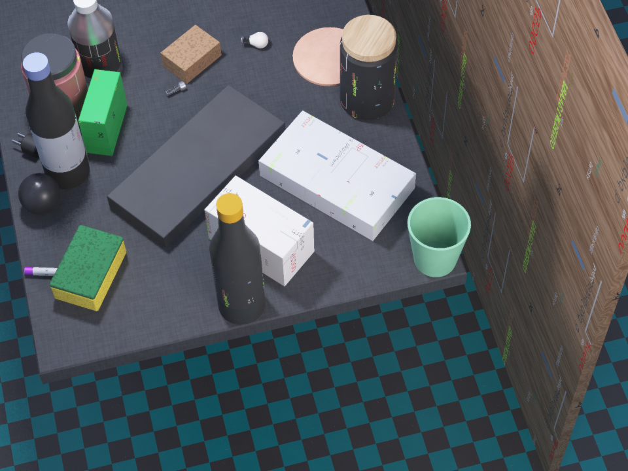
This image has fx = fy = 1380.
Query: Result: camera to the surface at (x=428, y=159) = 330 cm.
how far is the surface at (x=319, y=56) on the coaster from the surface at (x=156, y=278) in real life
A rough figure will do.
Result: About 48 cm
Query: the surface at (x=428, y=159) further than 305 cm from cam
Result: Yes
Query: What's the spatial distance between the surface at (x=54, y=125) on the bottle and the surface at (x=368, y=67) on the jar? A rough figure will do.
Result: About 48 cm
